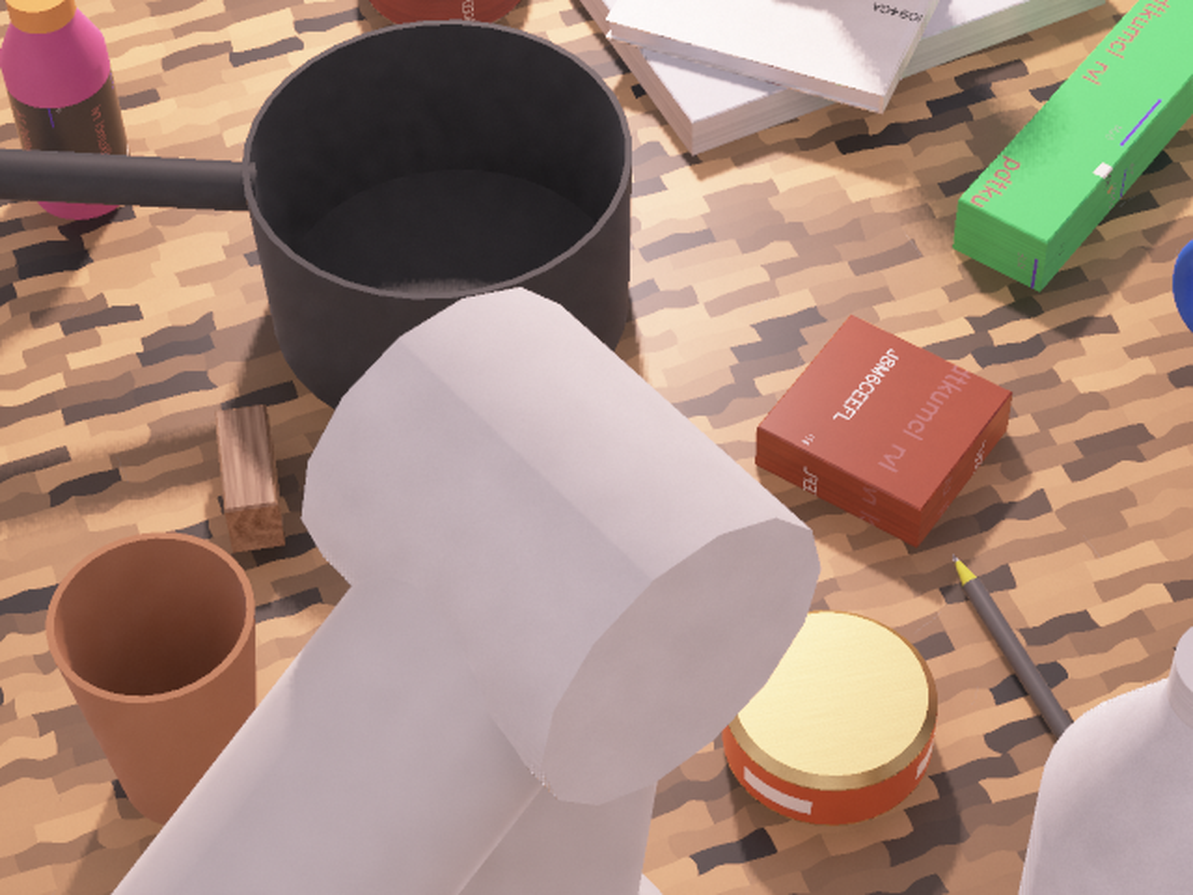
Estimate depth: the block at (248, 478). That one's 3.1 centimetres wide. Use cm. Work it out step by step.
True size = 3.1 cm, as given
Endpoints: (222, 481), (276, 475)
Apparent size = sqrt((276 - 222)**2 + (481 - 475)**2) = 54 px
Focal length ~ 2720 px
Distance = focal length * true size / apparent size = 2720 * 3.1 / 54 = 156.1 cm
